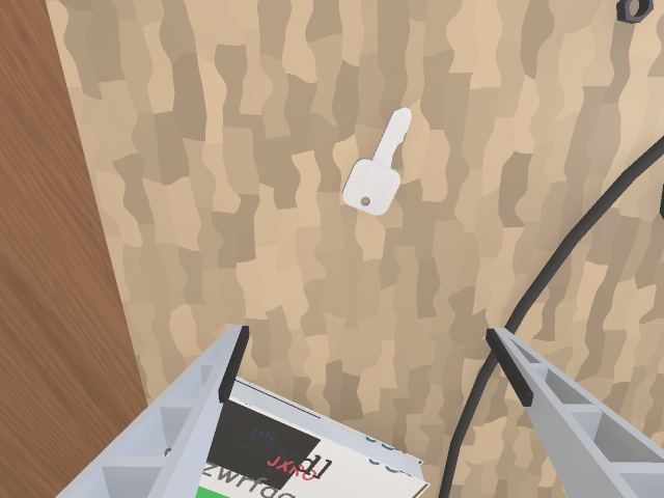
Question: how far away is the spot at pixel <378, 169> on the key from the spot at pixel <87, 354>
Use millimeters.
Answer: about 162 mm

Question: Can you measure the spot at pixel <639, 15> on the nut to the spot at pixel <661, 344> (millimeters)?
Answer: about 156 mm

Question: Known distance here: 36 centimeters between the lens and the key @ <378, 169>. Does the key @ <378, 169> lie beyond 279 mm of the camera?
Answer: yes

